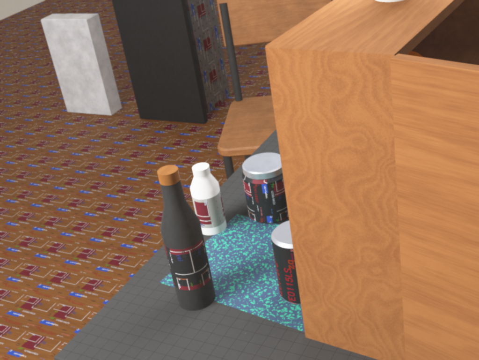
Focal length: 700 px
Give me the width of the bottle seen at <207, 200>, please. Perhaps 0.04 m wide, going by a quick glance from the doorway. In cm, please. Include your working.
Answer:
Depth: about 122.8 cm
Edges: (193, 201), (220, 196)
Apparent span = sqrt((220 - 193)^2 + (201 - 196)^2) = 27 px
True span = depth * apparent span / focal length = 122.8 * 27 / 700 = 4.7 cm
